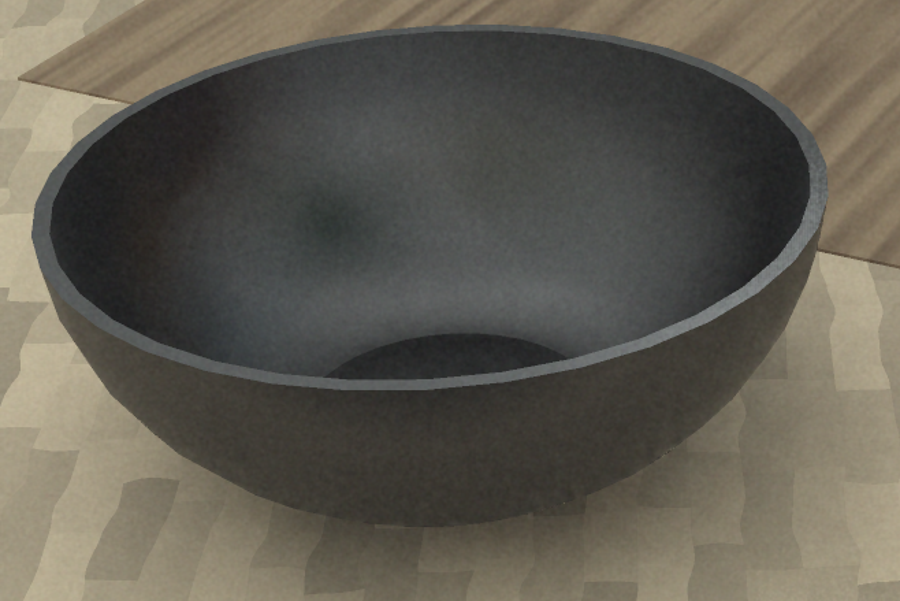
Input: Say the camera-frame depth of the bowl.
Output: 0.513m
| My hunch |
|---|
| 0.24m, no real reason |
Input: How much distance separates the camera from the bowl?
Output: 0.513m
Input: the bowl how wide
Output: 0.124m
